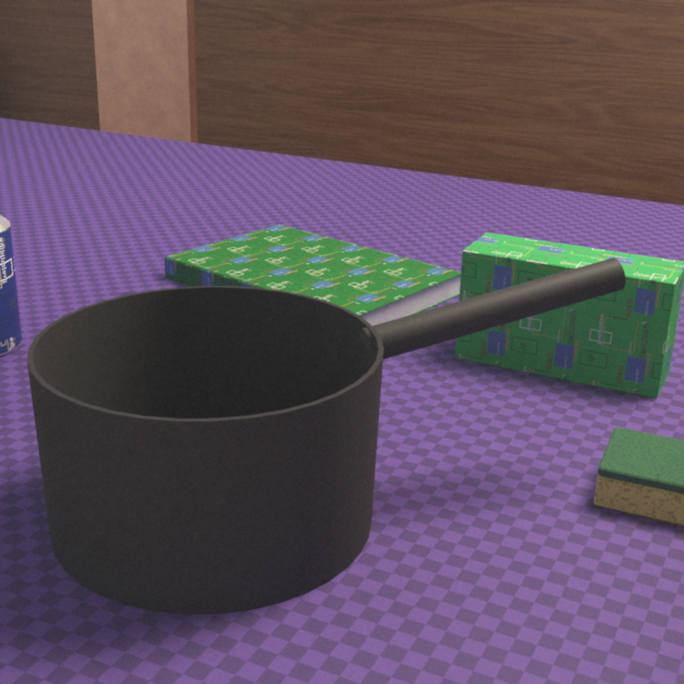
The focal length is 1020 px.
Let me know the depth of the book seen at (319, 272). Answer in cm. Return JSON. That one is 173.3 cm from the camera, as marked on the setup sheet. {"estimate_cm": 173.3}
